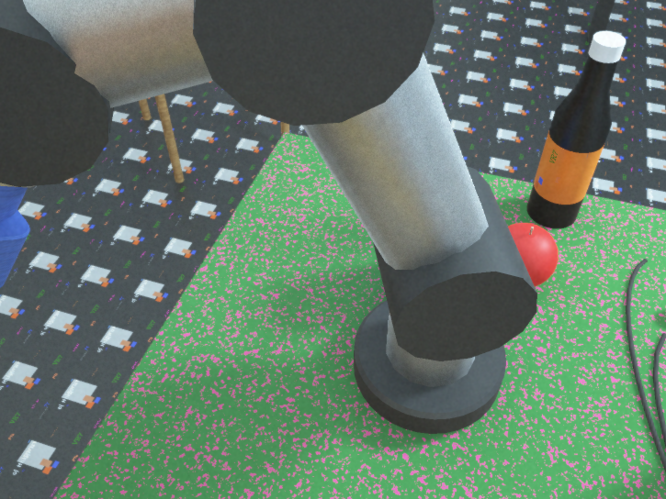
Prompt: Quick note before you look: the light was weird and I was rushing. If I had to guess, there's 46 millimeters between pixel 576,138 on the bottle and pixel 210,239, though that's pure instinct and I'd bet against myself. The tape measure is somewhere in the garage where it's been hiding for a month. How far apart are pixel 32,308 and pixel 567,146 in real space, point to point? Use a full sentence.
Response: The direct distance between pixel 32,308 and pixel 567,146 works out to 1533 millimeters.

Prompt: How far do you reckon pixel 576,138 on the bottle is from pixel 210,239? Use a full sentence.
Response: The vector from pixel 576,138 on the bottle to pixel 210,239 has a length of 1405 millimeters.

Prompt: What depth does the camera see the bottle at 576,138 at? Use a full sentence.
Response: Measured from the camera, the bottle at 576,138 is 670 millimeters away.

